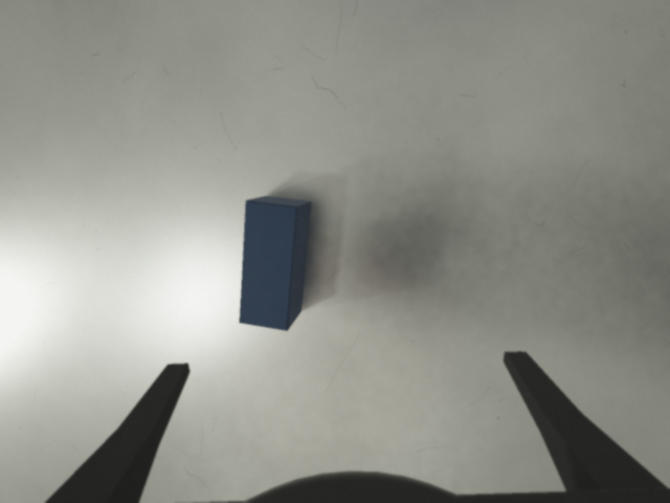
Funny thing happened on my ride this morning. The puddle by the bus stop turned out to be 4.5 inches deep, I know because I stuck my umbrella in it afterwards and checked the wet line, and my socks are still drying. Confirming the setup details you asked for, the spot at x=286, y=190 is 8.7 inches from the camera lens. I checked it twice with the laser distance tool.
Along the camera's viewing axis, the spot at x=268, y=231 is 7.7 inches out.
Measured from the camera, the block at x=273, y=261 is 7.8 inches away.
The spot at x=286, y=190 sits 8.7 inches from the camera.
